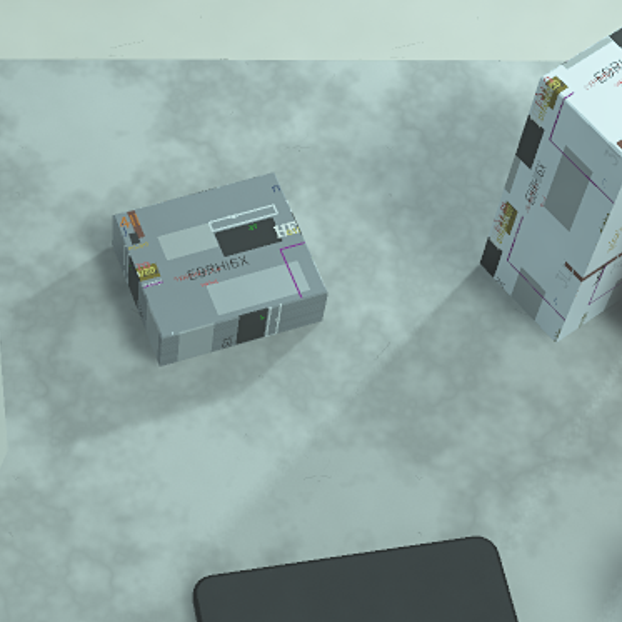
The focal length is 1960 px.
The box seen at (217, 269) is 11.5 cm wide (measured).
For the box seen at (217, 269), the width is 11.5 cm.
